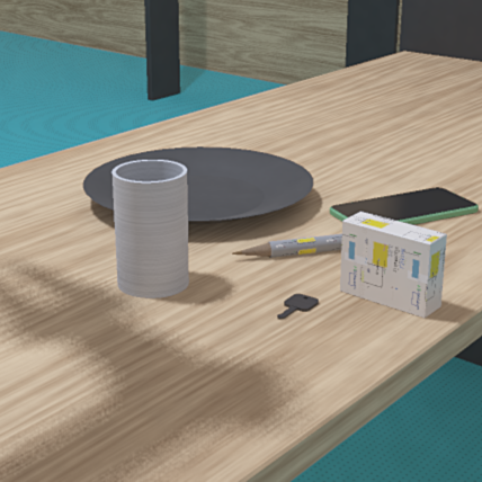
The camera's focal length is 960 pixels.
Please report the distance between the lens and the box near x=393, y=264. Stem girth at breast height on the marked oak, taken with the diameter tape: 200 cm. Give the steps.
True size ~ 9.0 cm
Edges: (341, 251), (443, 278)
Size in the image = sqrt((443 - 341)**2 + (278 - 251)**2) = 106 px
Depth = focal length * true size / size in the image = 960 * 9.0 / 106 = 81.5 cm
